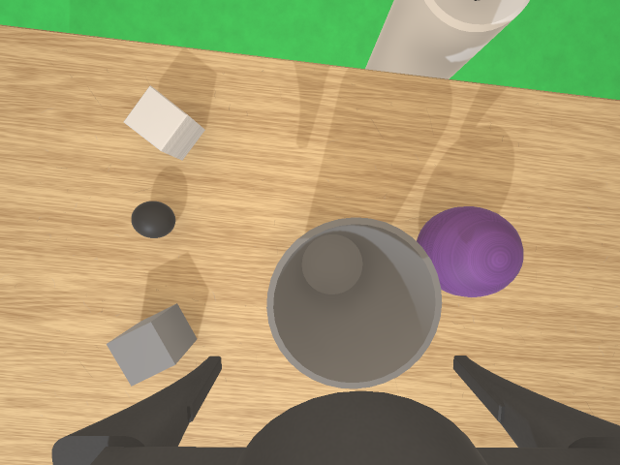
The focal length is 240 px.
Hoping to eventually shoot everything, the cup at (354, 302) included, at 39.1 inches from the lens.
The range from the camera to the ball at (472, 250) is 5.6 inches.
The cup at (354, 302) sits 7 inches from the camera.
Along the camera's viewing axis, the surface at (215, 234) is 7.7 inches out.
